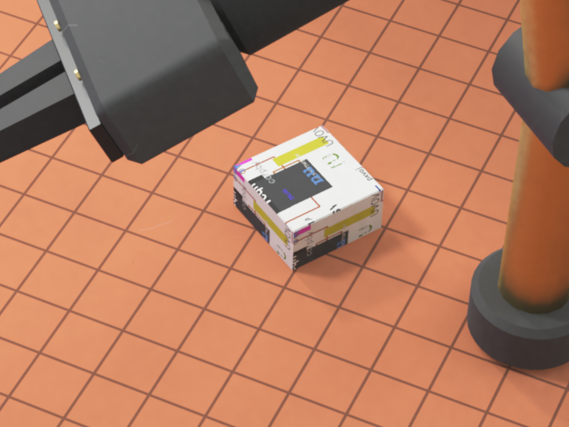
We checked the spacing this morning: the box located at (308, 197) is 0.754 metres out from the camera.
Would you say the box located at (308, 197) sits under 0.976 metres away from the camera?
yep
